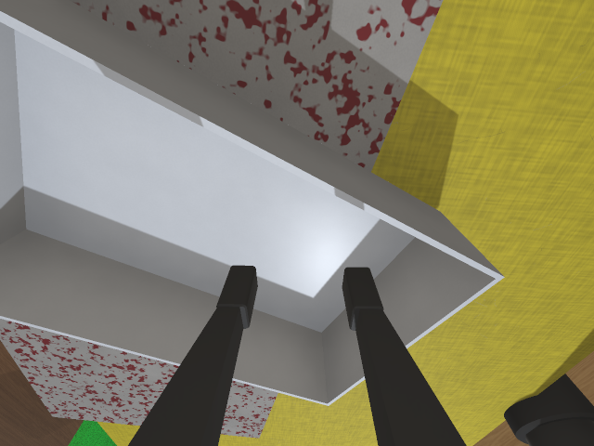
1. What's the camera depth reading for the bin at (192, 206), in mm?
150 mm
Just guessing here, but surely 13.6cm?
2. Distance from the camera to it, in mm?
150 mm
